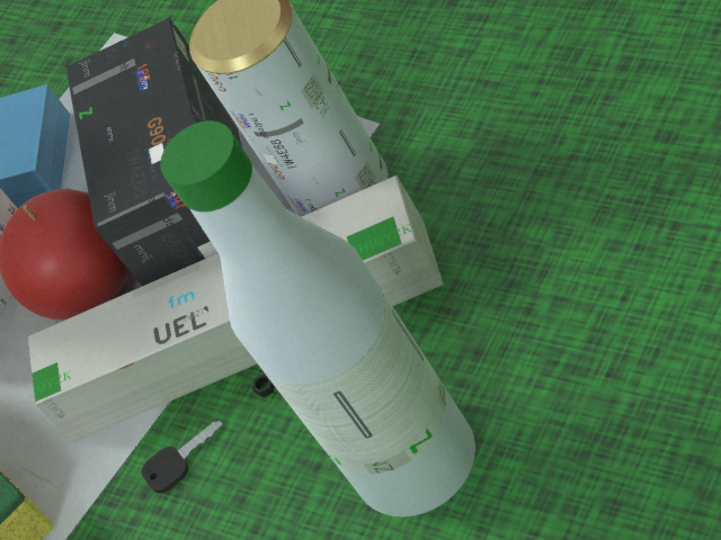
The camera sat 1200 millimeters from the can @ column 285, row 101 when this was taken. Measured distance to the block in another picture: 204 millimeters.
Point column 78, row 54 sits 1527 millimeters from the camera.
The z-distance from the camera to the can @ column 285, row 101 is 1200 millimeters.
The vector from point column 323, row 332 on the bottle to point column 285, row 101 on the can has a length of 243 millimeters.
